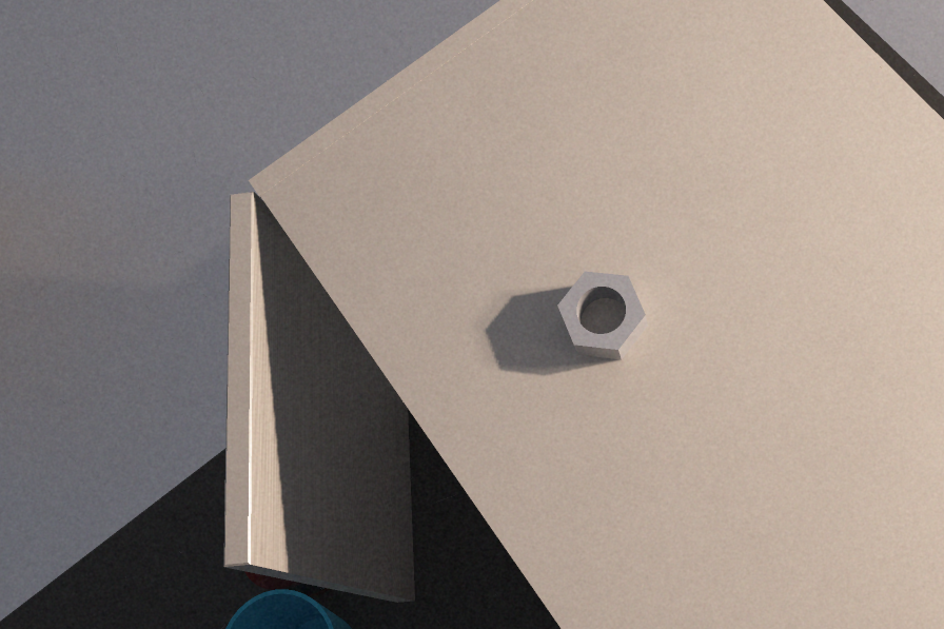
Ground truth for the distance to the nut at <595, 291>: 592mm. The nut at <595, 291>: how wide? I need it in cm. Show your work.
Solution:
Depth ≈ 59.2 cm (from the question)
Endpoints: (567, 330), (638, 300)
Size in the image = sqrt((638 - 567)^2 + (330 - 300)^2) = 77 px
Focal length ≈ 1190 px
True size = depth * size in the image / focal length = 59.2 * 77 / 1190 = 3.8 cm
